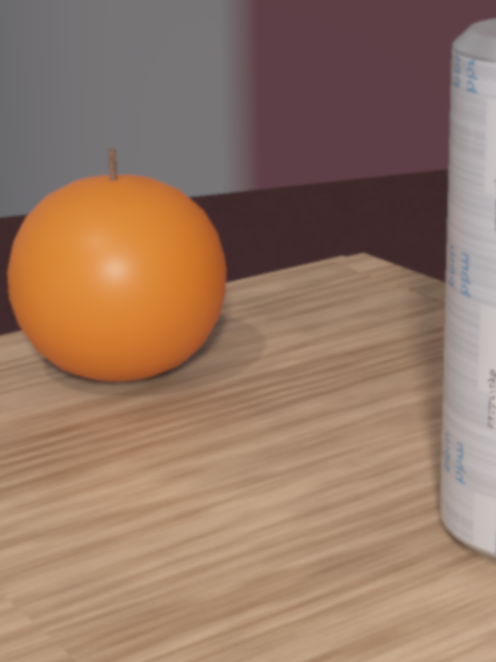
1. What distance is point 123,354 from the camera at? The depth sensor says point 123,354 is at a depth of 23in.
23in
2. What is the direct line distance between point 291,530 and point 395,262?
194.1in
